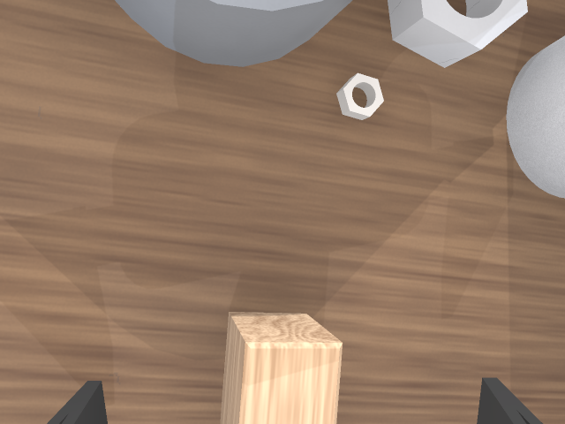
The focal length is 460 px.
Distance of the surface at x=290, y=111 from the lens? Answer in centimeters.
approx. 15.2 cm
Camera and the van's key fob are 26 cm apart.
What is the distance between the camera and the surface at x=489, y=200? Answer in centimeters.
approx. 17.1 cm
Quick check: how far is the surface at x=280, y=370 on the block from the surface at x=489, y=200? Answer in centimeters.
approx. 10.5 cm
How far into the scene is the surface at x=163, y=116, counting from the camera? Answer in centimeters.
approx. 14.2 cm
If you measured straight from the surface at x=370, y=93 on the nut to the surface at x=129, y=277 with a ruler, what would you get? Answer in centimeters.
approx. 9.9 cm
